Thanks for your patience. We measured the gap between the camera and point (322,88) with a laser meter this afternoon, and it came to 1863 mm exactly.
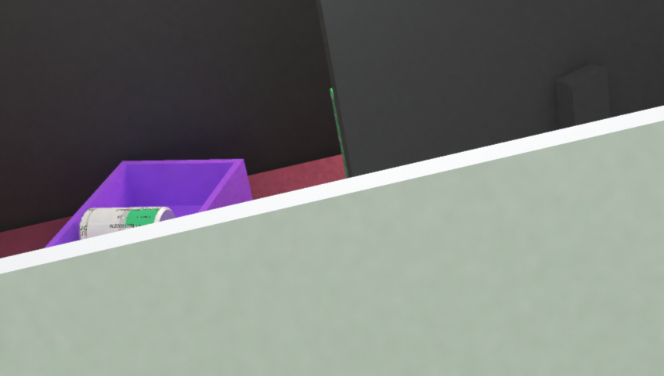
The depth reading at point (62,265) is 758 mm.
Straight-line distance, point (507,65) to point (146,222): 576 mm.
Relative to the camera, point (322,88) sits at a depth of 1863 mm.
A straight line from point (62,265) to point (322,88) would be 1134 mm long.
